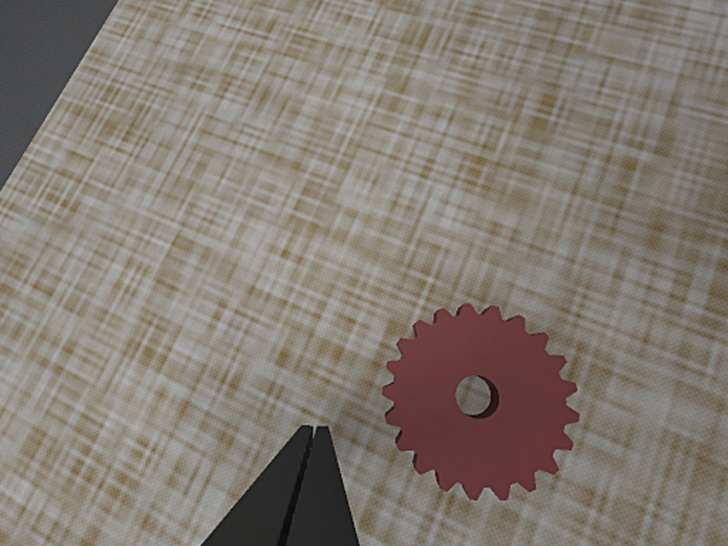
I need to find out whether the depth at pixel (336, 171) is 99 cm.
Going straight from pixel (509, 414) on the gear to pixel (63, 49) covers 168.2 cm.
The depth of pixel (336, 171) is 12 cm.
